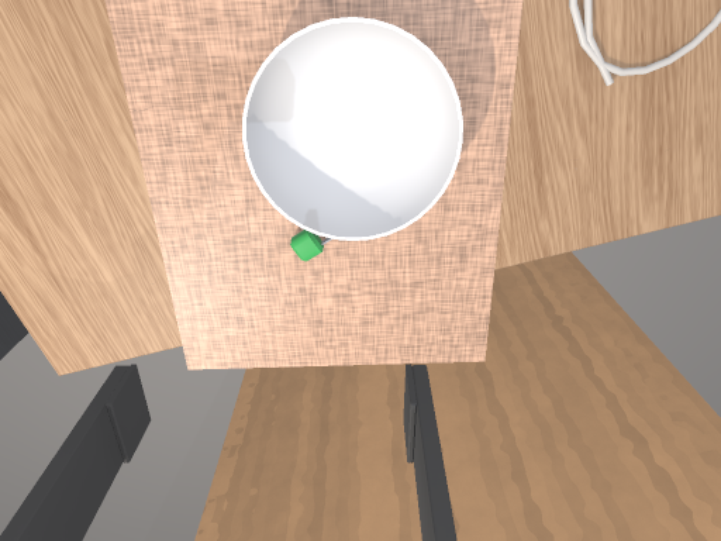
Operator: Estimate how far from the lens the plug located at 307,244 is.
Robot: 453 millimetres.
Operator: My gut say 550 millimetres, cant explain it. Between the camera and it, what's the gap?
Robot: 453 millimetres.
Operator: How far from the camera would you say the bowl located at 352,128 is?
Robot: 420 millimetres.
